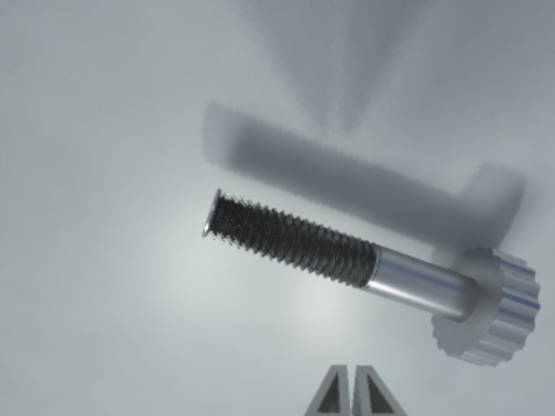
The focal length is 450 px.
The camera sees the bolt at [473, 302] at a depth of 0.136 m.
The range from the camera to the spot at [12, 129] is 0.147 m.
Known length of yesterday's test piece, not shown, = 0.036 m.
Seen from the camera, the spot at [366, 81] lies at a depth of 0.132 m.
